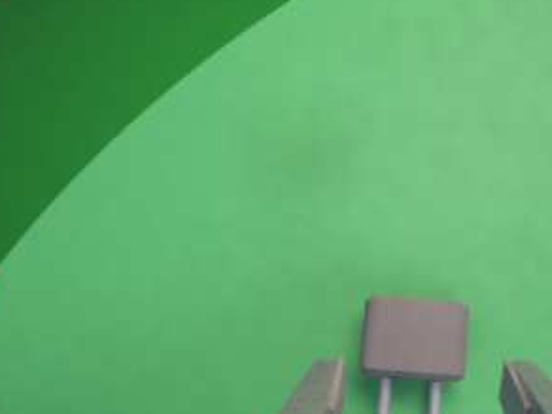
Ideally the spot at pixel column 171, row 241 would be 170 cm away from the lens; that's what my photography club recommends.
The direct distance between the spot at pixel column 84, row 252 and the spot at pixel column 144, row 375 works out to 7 cm.
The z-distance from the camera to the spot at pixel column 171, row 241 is 20.5 cm.
